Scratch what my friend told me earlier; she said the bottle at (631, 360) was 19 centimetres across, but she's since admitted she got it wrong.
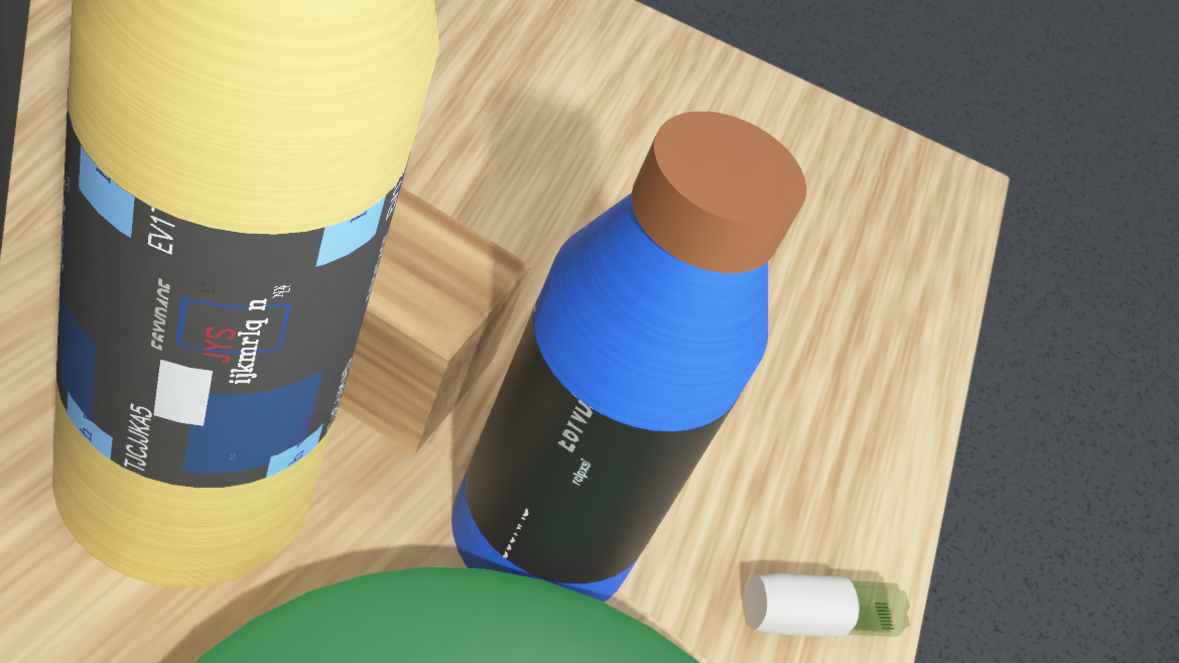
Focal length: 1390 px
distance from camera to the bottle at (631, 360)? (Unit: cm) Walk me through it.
Actual span ≈ 4.5 cm
Edge pixels: (531, 312), (737, 399)
Span in the image = sqrt((737 - 531)^2 + (399 - 312)^2) = 224 px
Distance = focal length * actual span / span in the image = 1390 * 4.5 / 224 = 27.9 cm
